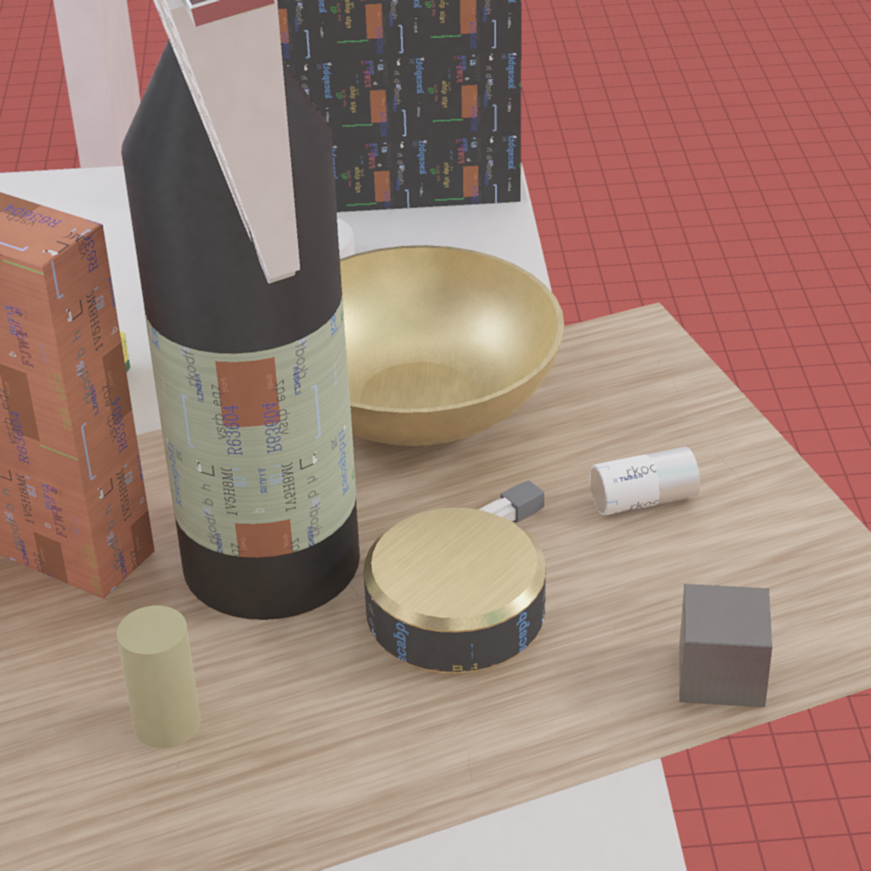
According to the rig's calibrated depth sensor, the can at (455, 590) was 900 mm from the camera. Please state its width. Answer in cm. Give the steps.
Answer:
Depth ≈ 90.0 cm, as given
Edges: (365, 590), (544, 590)
Span in pixels = 544 - 365 = 179 px
Focal length ≈ 1820 px
Physical span = depth × span in pixels / focal length = 90.0 × 179 / 1820 = 8.9 cm
